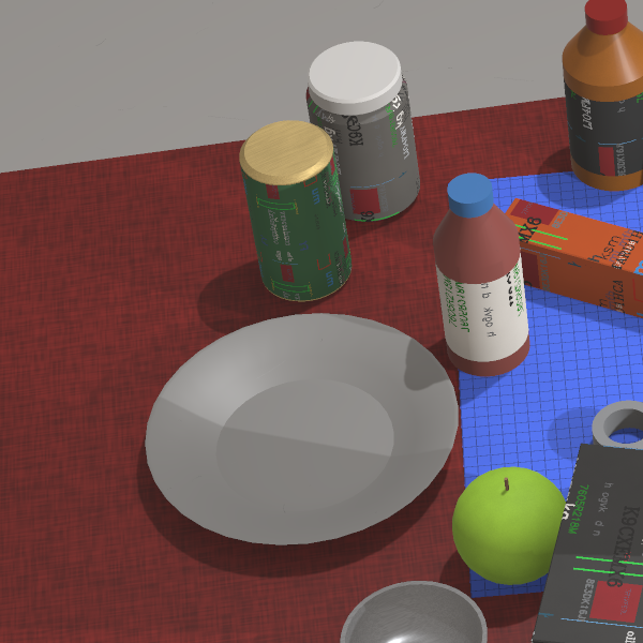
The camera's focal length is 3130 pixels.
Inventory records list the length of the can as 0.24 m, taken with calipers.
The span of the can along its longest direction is 0.24 m.
